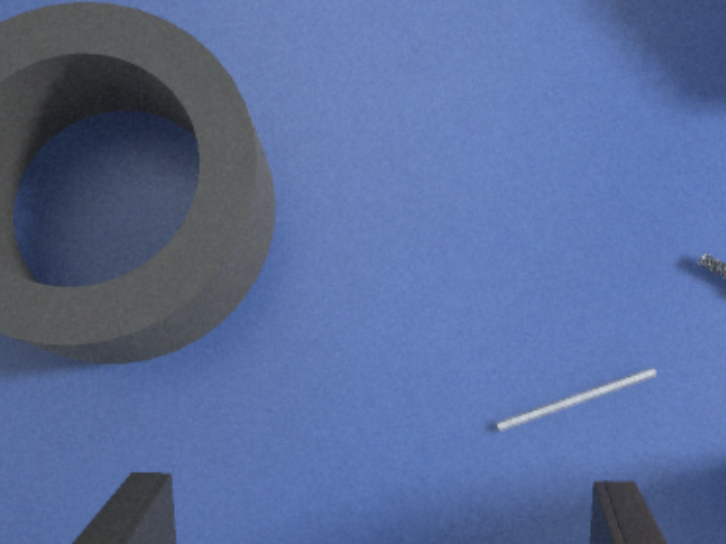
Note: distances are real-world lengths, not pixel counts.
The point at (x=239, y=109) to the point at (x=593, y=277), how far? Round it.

About 0.14 m

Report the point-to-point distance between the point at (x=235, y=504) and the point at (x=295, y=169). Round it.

About 0.12 m

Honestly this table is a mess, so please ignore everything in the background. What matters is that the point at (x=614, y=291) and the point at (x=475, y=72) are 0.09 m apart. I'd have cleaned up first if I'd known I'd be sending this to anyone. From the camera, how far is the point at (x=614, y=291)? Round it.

About 0.31 m

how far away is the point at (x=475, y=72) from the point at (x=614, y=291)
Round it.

0.09 m

